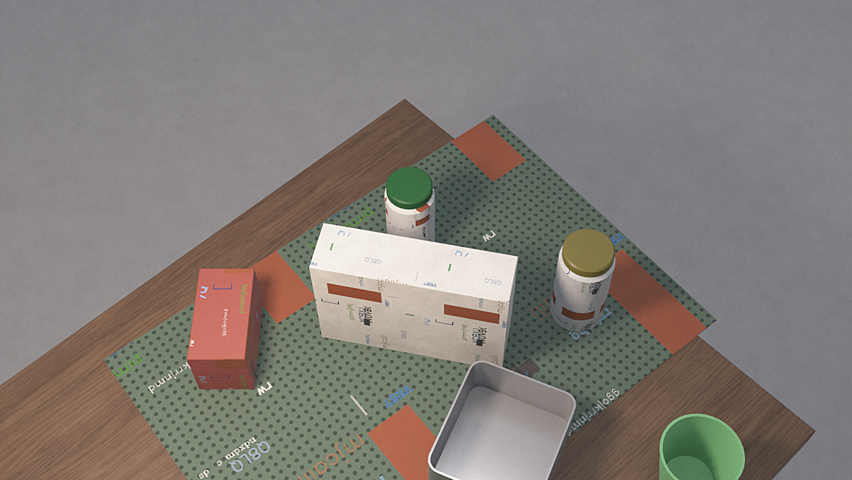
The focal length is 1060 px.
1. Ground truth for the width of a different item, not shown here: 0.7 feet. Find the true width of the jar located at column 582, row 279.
About 0.2 feet
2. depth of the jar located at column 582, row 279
About 3.9 feet
